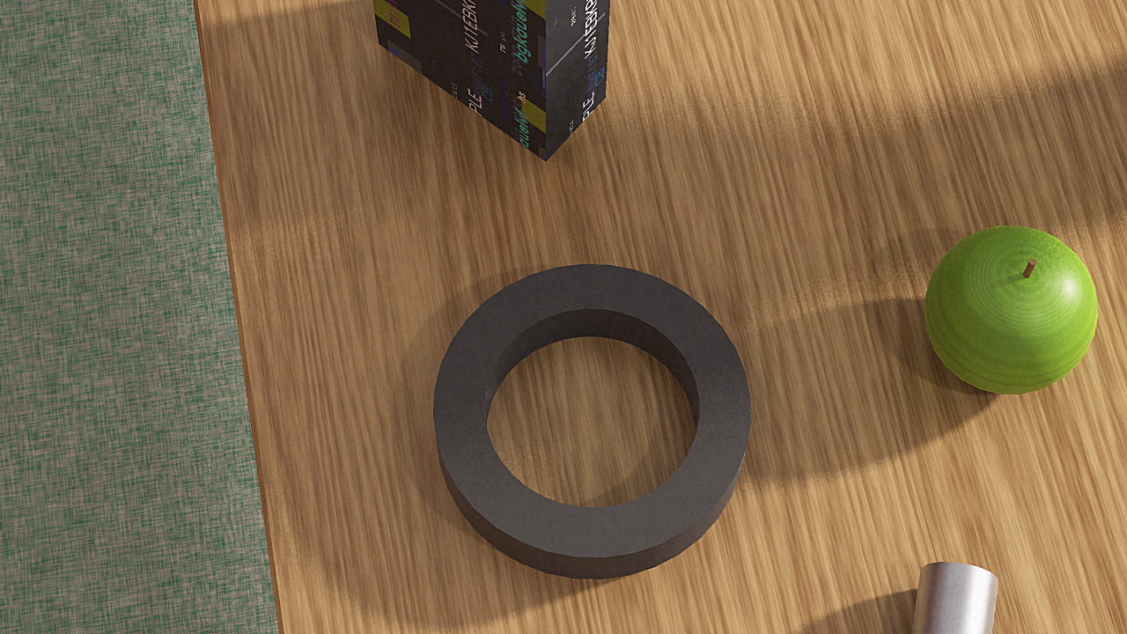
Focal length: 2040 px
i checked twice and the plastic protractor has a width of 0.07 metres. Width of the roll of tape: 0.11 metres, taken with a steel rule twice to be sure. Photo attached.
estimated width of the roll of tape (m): 0.11
